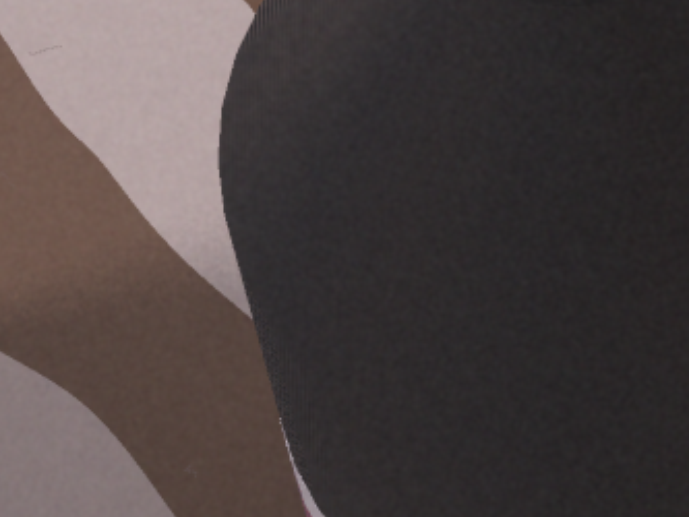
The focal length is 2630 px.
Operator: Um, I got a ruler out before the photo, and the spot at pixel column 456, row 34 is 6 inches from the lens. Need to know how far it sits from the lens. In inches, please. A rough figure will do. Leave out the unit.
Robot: 6
